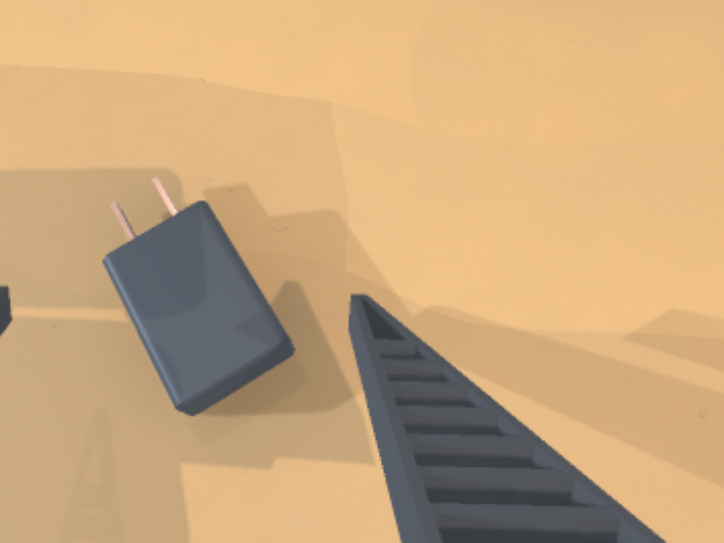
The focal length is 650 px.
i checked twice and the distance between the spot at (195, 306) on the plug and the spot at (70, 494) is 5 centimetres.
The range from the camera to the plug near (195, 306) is 13 centimetres.
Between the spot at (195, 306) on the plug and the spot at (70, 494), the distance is 5 centimetres.
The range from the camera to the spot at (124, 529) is 14 centimetres.
